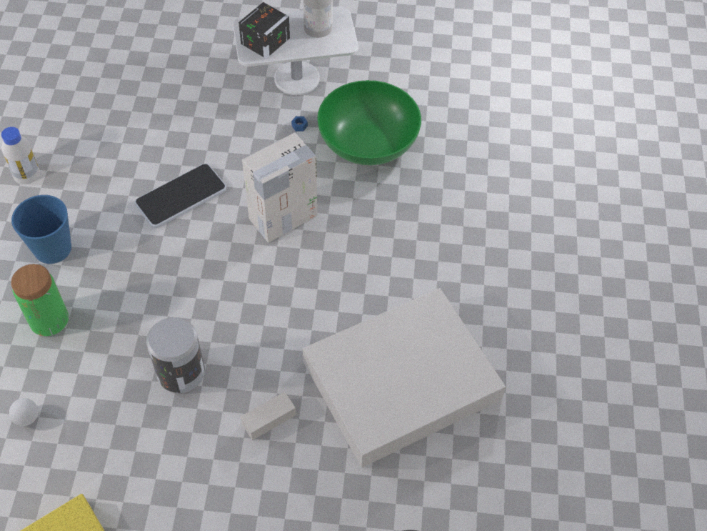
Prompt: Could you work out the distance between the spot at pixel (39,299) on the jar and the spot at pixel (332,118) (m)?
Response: Approximately 0.62 meters.

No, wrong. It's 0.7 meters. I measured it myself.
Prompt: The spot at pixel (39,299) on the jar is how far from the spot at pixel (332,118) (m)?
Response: 0.7 meters.

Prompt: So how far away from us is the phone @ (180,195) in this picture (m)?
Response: Approximately 1.92 meters.

